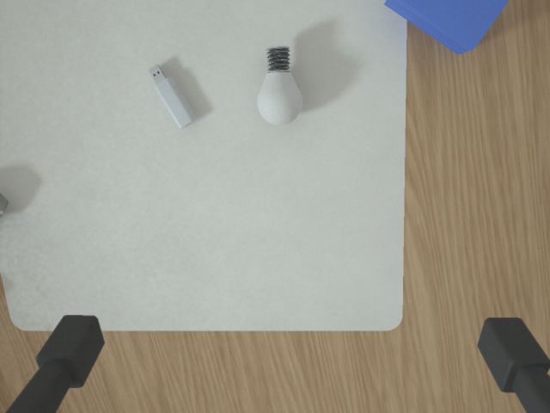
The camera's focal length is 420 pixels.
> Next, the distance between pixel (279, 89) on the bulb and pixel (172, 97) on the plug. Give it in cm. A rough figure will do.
8 cm or so.
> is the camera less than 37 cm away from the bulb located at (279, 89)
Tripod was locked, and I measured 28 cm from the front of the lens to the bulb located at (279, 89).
Yes.
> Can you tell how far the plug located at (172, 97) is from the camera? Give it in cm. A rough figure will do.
The camera is 31 cm from the plug located at (172, 97).
